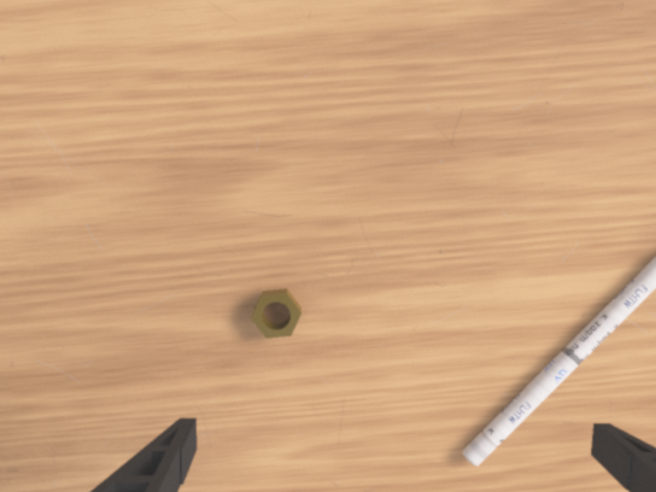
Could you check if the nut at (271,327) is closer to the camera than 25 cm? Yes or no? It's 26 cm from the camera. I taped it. no
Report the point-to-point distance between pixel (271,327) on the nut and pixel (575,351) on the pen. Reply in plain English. 14.6 cm
